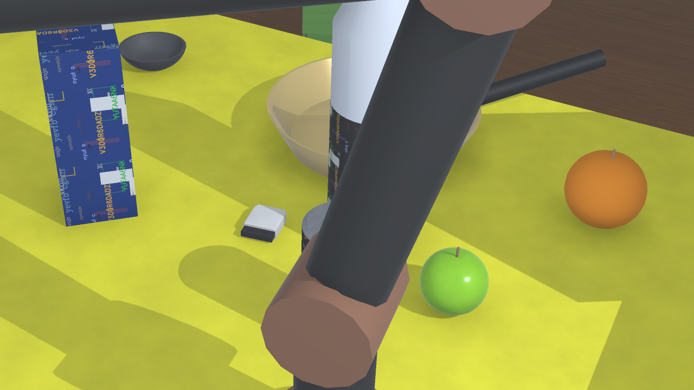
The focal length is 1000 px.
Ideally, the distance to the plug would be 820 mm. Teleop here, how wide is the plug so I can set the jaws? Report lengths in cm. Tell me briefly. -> It measures about 3.7 cm.
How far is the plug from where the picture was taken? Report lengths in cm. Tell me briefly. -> Close to 98.6 cm.
